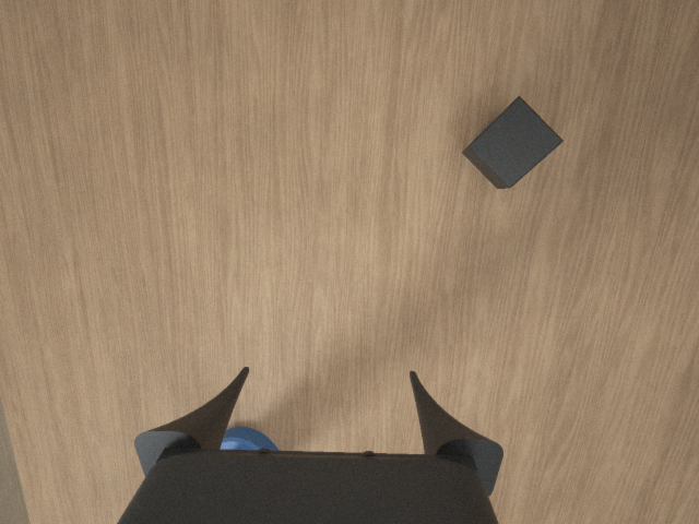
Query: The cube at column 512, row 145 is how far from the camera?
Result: 20.5 centimeters
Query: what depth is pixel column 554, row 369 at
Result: 27 centimeters
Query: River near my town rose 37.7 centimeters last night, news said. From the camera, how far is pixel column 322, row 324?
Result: 31.2 centimeters
